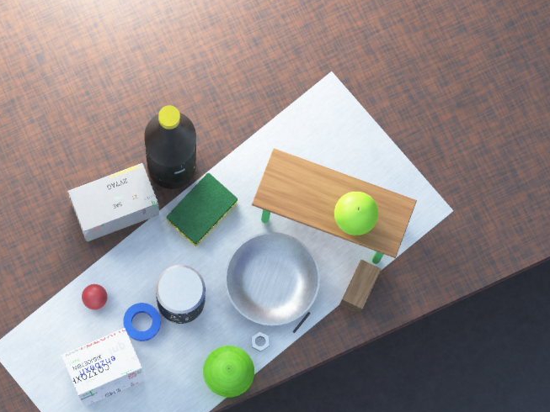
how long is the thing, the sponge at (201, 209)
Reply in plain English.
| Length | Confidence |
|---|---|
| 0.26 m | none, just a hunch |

I'd put the sponge at (201, 209) at 0.1 m.

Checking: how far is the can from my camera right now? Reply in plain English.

I'd estimate 2.72 m.

